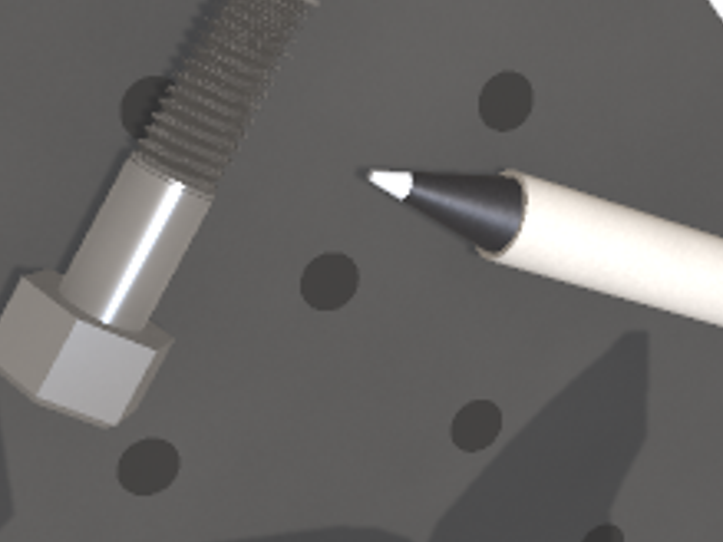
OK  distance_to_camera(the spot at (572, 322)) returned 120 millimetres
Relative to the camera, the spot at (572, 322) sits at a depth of 120 millimetres.
